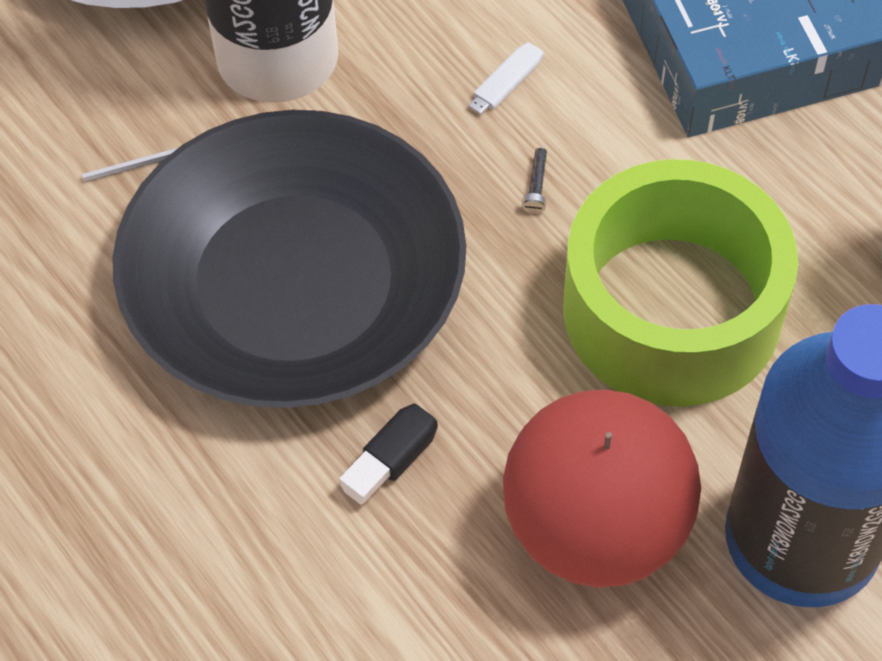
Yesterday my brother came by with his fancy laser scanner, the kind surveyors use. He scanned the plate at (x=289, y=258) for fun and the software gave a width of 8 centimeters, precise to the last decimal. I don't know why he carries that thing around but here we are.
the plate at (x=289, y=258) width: 8 centimeters
